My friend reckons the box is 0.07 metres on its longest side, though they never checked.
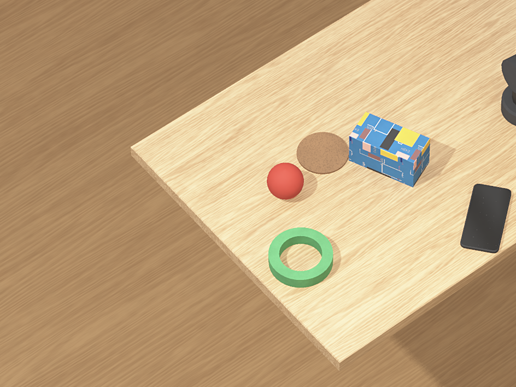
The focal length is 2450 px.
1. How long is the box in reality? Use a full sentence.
The true length of the box, not its pixel size, is 0.15 metres.
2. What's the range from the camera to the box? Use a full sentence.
The box has a depth from the camera of 4.39 metres.
